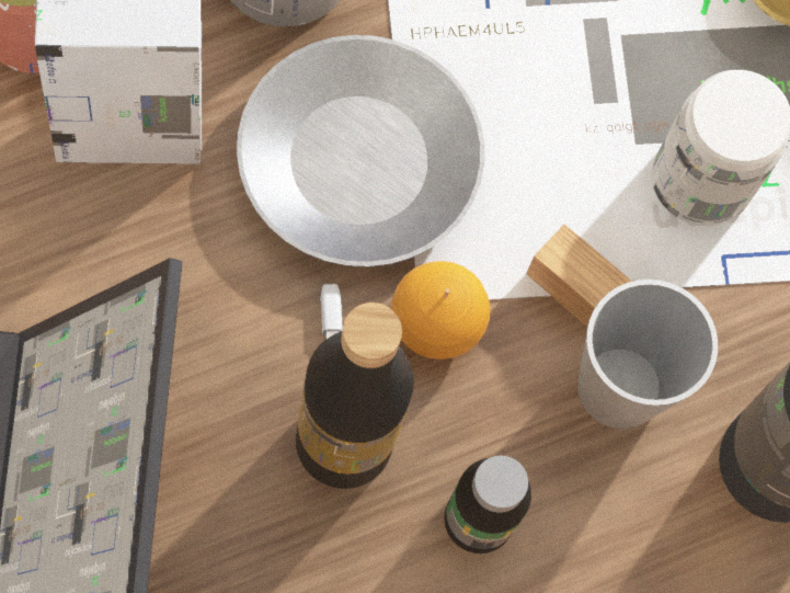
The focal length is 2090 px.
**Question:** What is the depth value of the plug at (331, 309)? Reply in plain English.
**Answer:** 1299 mm or so.

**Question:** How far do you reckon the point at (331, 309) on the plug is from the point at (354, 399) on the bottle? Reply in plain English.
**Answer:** Around 184 mm, point to point.

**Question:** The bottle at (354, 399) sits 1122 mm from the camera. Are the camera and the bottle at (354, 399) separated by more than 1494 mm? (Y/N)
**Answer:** N

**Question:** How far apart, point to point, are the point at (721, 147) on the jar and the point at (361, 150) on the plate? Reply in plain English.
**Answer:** It comes to 232 mm.

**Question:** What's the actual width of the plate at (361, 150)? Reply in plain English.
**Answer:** 155 mm wide.

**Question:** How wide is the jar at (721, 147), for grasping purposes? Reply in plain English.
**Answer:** 64 mm

